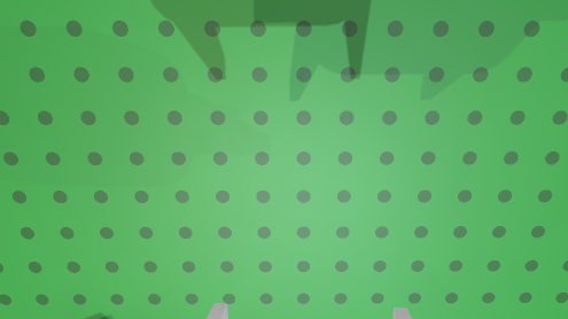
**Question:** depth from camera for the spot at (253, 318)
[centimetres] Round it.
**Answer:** Around 31 cm

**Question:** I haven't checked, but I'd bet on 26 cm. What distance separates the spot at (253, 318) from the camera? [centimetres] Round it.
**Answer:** Around 31 cm

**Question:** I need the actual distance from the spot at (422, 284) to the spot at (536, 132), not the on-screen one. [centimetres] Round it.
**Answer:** Around 12 cm

